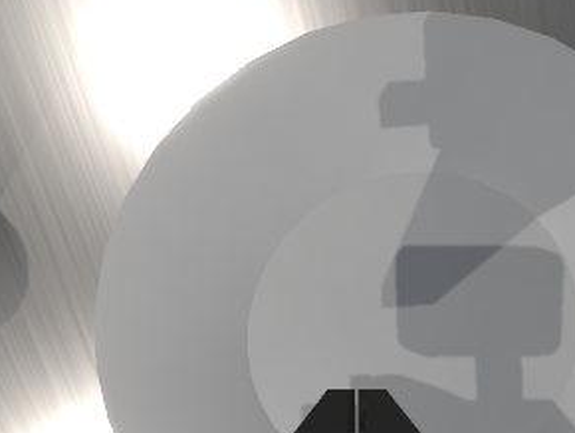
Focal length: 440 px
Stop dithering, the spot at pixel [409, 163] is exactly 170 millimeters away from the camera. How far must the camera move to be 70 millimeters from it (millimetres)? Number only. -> 100
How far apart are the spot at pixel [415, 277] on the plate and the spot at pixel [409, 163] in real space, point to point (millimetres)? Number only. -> 46
